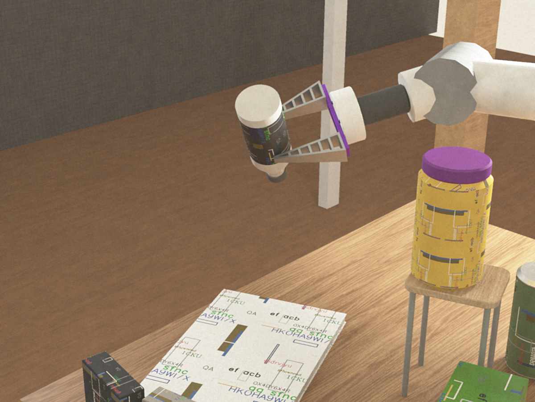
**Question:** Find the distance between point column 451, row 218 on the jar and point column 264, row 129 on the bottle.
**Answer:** 36.9 cm

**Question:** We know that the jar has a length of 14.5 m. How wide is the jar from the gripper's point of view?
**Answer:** 7.2 cm

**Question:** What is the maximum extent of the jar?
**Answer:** 14.5 m can't be right. It looks like about 14.5 cm.

